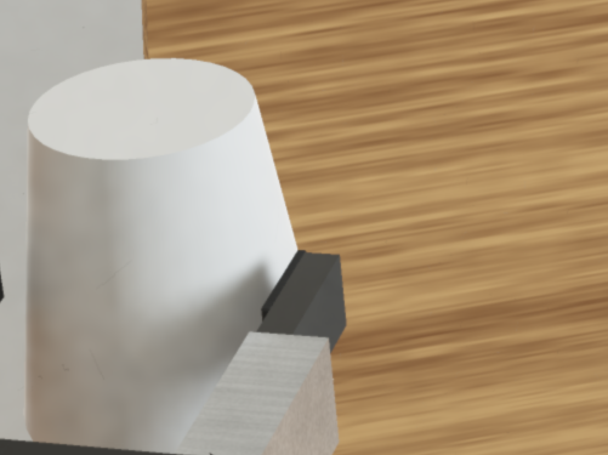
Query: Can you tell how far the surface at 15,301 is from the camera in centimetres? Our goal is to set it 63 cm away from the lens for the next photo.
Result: 232.2 cm.
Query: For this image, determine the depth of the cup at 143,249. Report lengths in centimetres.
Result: 74.6 cm.
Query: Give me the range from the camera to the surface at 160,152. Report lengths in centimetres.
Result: 74.1 cm.
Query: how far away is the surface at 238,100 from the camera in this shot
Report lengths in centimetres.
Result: 76.2 cm.
